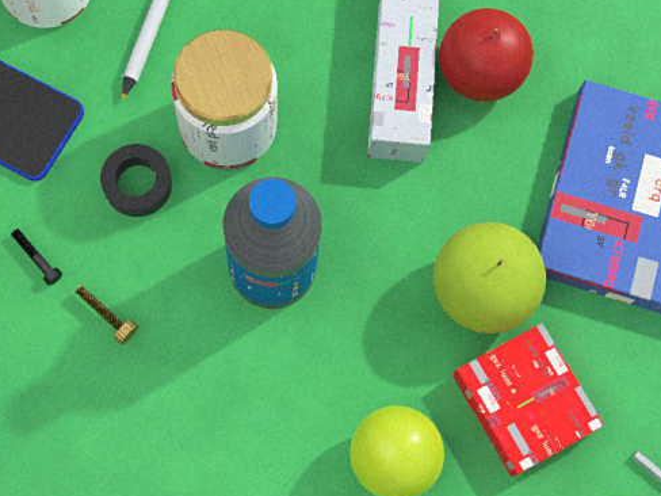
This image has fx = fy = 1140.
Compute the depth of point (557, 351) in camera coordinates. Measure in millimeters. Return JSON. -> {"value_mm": 852}
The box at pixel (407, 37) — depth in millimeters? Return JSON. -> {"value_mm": 902}
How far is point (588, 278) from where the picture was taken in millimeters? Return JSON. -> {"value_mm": 871}
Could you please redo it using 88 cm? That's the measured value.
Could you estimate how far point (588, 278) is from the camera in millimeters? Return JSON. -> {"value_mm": 880}
